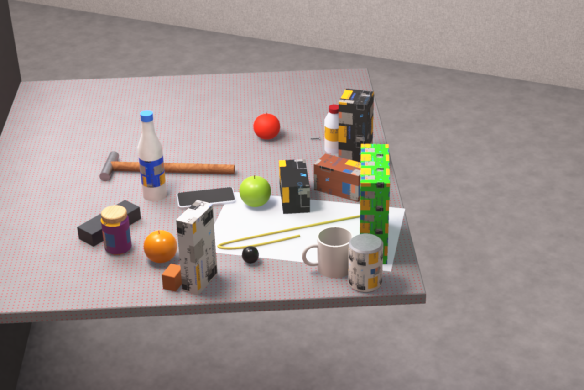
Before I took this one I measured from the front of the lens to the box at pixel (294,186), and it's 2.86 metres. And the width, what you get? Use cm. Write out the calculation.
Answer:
Distance from the camera = 286.0 cm (your figure)
Endpoints: (279, 187), (309, 185)
Span in the image = √((309 - 279)² + (187 - 185)²) = 30 px
Focal length ≈ 1070 px
Real span = distance from the camera × span in the image / focal length = 286.0 × 30 / 1070 = 8.0 cm
